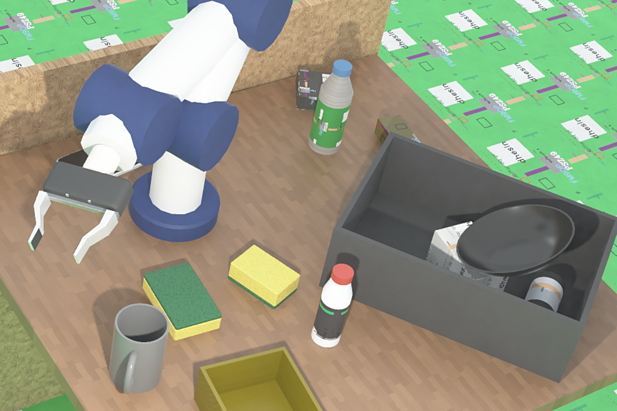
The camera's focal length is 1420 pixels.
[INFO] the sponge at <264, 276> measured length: 0.1 m
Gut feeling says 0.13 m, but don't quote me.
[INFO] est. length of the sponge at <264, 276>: 0.1 m
